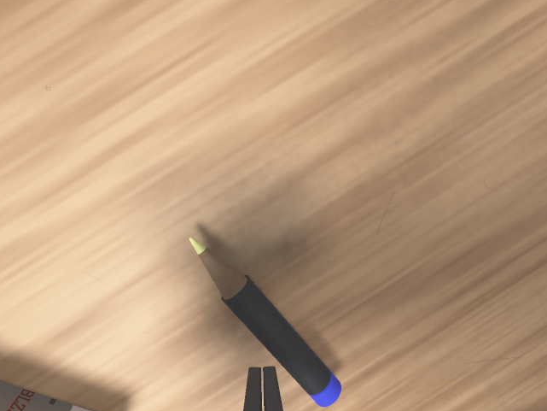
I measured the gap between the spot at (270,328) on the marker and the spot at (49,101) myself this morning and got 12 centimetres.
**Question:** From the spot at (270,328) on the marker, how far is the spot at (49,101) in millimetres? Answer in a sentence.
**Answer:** I get 120 millimeters.

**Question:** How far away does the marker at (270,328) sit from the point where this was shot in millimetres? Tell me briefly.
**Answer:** 145 millimeters.

